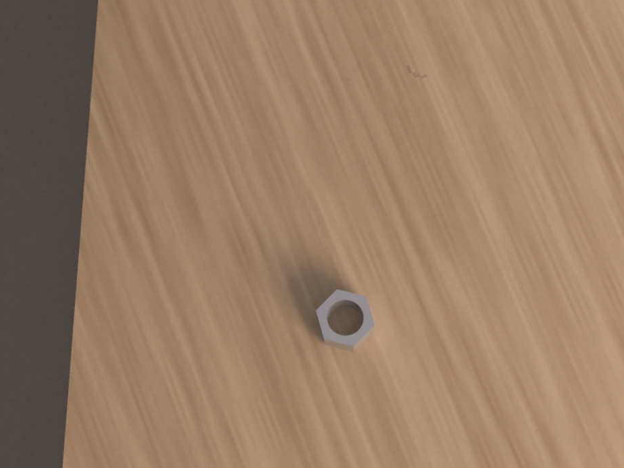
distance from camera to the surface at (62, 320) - 47 cm
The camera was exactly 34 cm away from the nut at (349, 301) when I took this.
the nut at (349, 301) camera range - 34 cm
